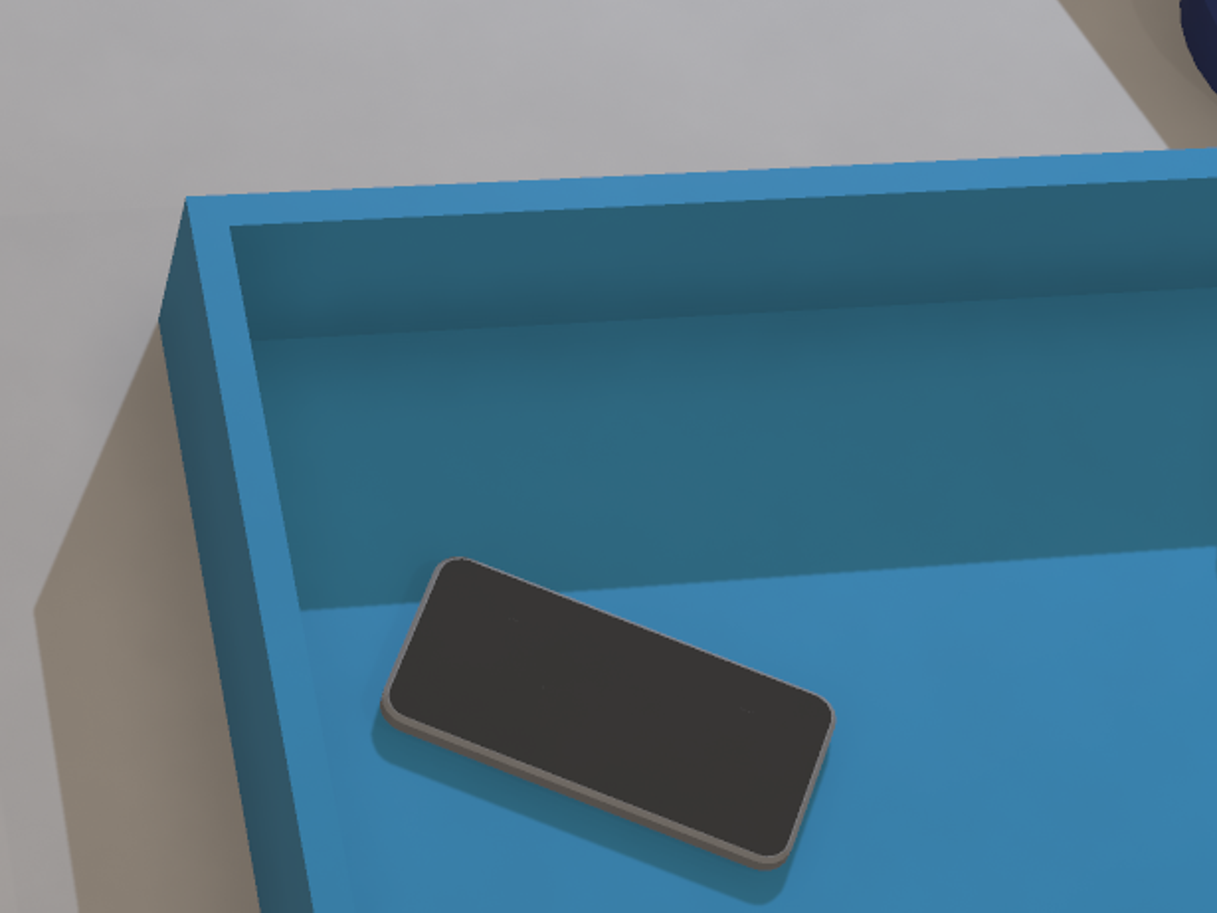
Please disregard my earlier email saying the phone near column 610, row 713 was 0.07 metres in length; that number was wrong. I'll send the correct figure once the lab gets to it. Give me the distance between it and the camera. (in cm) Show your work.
Physical span ≈ 14.7 cm
Opposite edges: (407, 633), (811, 791)
Span in the image = √((811 - 407)² + (791 - 633)²) = 434 px
Focal length ≈ 5330 px
Distance = focal length · physical span / span in the image = 5330 · 14.7 / 434 = 180.5 cm
